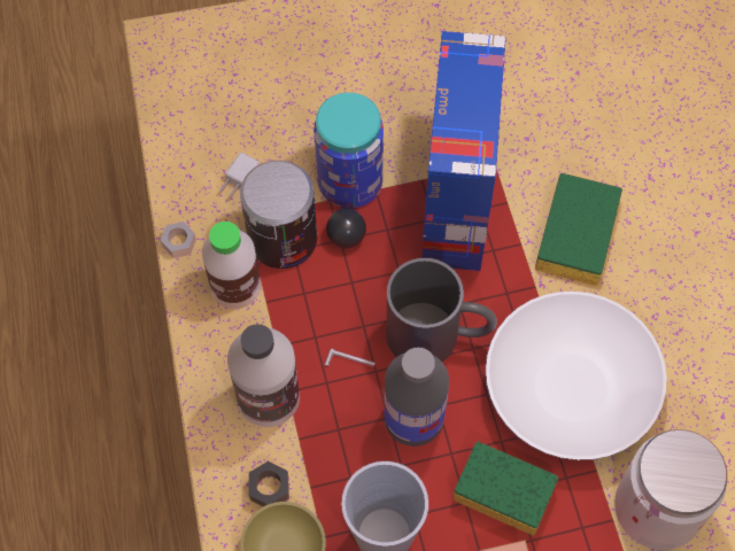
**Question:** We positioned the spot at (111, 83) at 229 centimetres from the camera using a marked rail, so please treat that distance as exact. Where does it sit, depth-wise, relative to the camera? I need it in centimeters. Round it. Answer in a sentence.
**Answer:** Seen from the camera, the spot at (111, 83) lies at a depth of 229 centimetres.

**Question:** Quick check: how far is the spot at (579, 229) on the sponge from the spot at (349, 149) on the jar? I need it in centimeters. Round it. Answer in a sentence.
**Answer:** Taking depth into account, the spot at (579, 229) on the sponge and the spot at (349, 149) on the jar are 26 centimetres apart.

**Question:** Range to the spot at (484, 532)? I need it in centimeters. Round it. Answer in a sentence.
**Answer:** The depth of the spot at (484, 532) is 134 centimetres.

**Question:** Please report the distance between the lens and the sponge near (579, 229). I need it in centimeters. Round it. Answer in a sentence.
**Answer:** The camera is separated from the sponge near (579, 229) by 144 centimetres.

